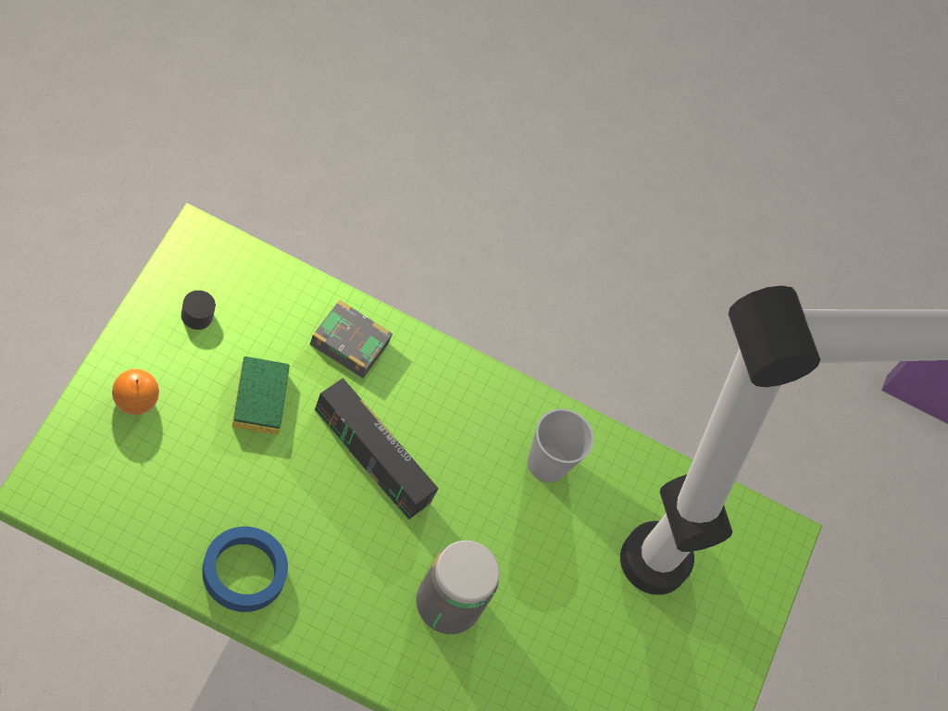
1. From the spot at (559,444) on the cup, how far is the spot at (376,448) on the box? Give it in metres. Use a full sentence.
Between the spot at (559,444) on the cup and the spot at (376,448) on the box, the distance is 0.26 m.
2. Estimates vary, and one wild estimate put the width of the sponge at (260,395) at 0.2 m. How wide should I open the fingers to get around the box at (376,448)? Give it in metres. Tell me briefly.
For the box at (376,448), the width is 0.06 m.
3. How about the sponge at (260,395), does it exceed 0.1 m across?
no
